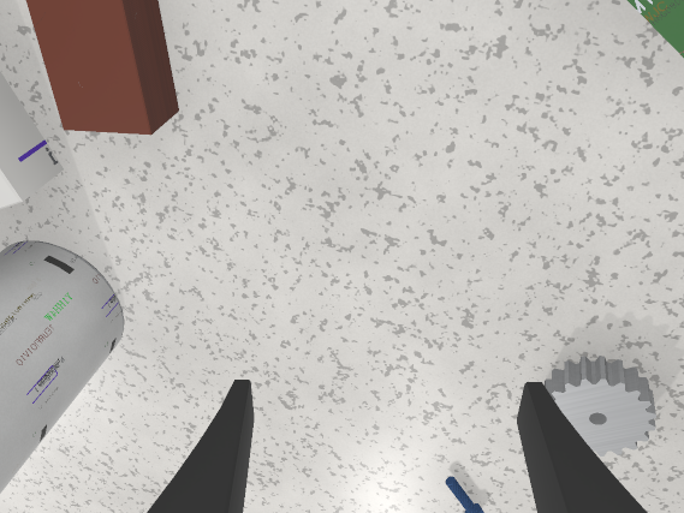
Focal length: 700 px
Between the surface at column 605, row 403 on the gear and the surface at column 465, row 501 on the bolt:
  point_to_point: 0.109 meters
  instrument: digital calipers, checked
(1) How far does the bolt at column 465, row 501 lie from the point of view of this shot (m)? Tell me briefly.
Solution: It's 0.377 meters away.
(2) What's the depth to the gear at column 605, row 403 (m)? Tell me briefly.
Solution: That's 0.306 meters.
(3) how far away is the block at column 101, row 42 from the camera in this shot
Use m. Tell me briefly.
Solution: That's 0.258 meters.
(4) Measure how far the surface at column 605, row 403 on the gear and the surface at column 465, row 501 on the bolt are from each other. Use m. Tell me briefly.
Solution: I get 0.109 meters.
